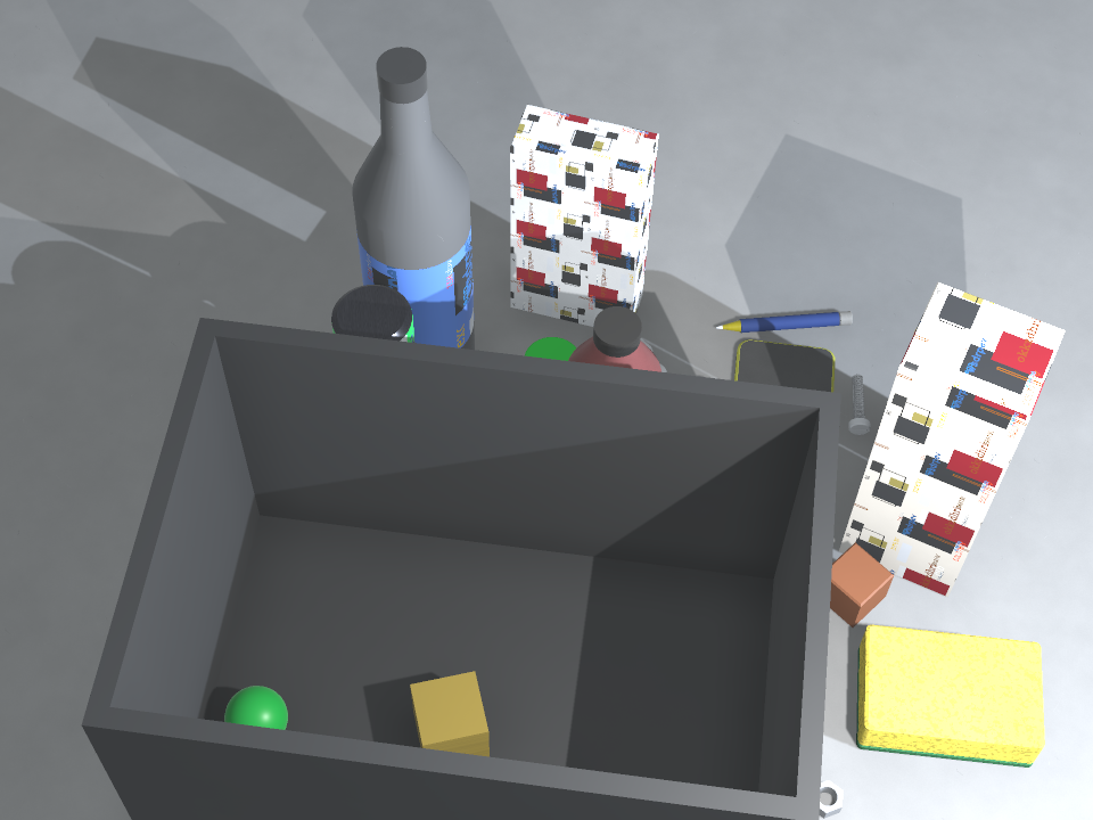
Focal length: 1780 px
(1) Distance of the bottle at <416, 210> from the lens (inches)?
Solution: 44.3
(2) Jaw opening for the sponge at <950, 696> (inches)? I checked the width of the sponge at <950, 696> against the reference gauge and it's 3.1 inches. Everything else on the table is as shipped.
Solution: 3.1
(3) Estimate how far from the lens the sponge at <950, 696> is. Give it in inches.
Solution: 44.6
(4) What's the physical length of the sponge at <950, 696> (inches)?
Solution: 4.6
